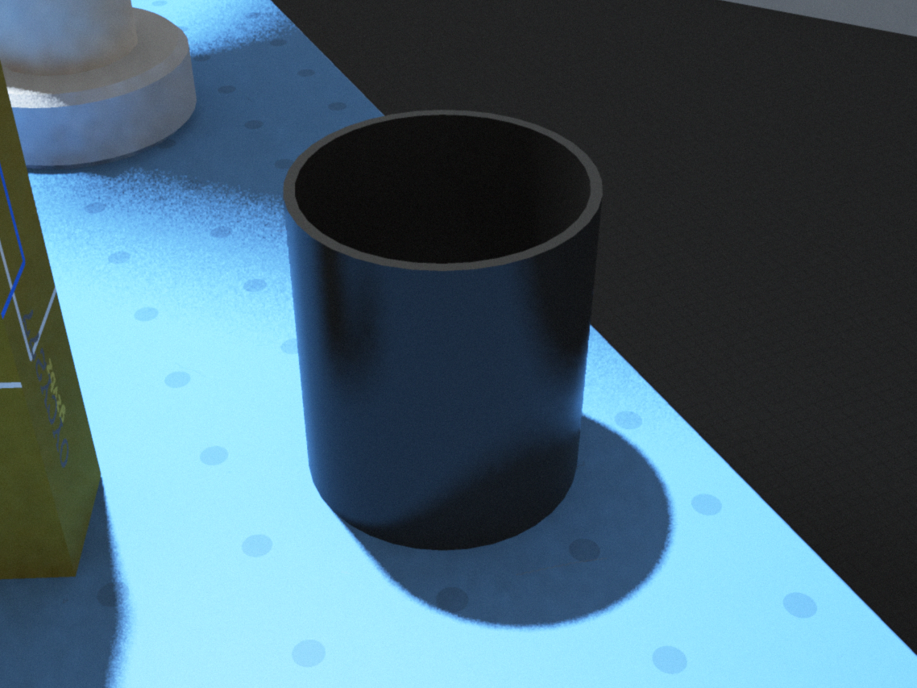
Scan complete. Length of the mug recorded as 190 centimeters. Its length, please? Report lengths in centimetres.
I think there's been a mix-up: it looks like 12.4 centimeters, not 190 centimeters.
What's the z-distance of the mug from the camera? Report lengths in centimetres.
28.6 centimeters.
